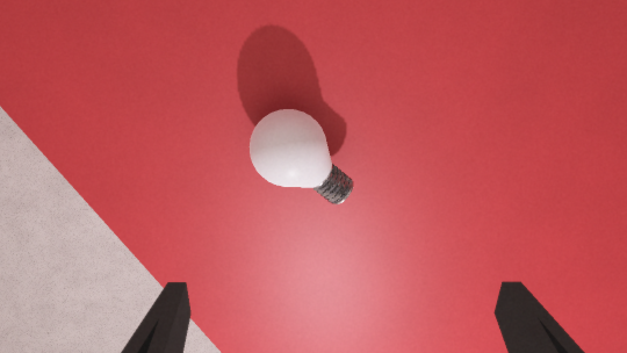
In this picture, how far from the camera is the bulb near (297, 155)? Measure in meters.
0.371 metres
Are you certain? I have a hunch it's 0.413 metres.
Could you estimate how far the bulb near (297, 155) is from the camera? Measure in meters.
0.371 metres
